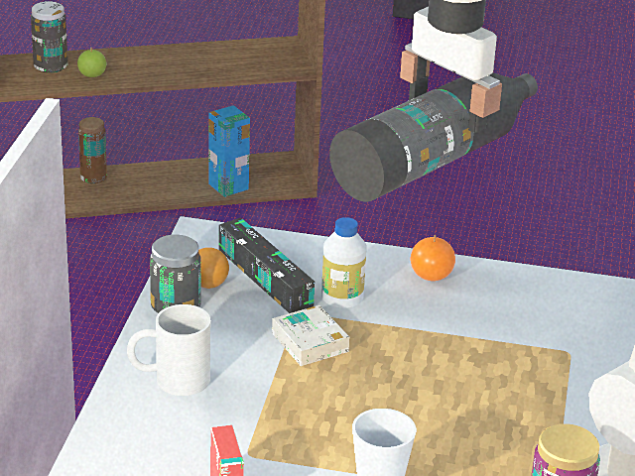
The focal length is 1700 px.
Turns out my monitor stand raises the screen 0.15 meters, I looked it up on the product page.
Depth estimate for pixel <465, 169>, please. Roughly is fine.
4.1 meters

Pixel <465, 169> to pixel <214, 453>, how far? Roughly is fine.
2.2 meters

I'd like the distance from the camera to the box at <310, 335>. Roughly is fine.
2.2 meters

